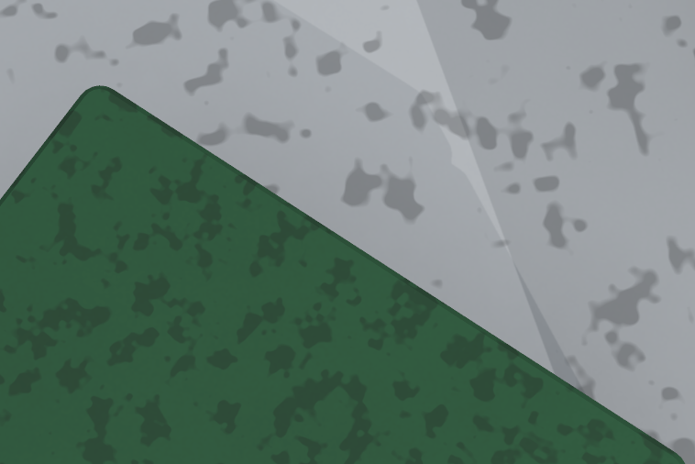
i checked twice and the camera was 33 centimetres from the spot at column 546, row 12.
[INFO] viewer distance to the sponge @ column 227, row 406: 28 centimetres.
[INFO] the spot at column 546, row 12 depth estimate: 33 centimetres.
